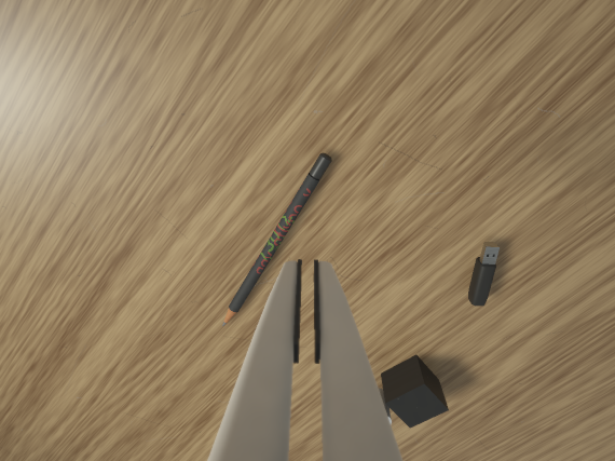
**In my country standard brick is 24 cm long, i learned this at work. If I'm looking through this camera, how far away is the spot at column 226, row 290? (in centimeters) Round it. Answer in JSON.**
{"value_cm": 27}

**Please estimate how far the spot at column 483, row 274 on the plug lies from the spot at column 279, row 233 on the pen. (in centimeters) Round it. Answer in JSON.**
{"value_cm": 13}

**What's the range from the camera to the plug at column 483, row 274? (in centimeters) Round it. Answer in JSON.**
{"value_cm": 25}

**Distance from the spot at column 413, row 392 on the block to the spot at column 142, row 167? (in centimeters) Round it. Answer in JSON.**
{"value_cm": 23}

